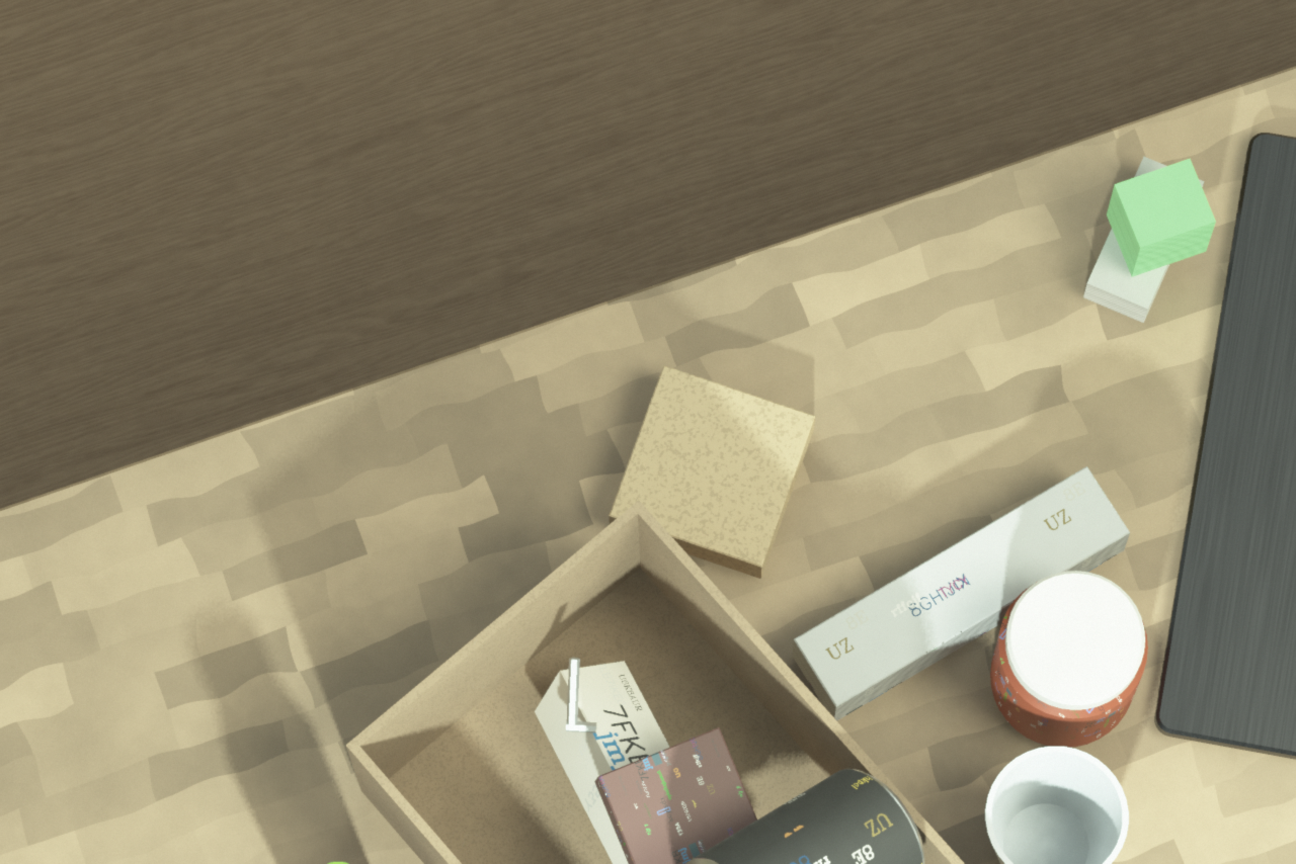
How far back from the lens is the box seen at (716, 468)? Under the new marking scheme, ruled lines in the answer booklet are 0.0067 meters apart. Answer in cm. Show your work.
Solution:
Physical size ≈ 8.9 cm
Edge pixels: (635, 443), (789, 498)
Apparent size = √((789 - 635)² + (498 - 443)²) = 164 px
Focal length ≈ 4800 px
Depth = focal length · physical size / apparent size = 4800 · 8.9 / 164 = 260.5 cm
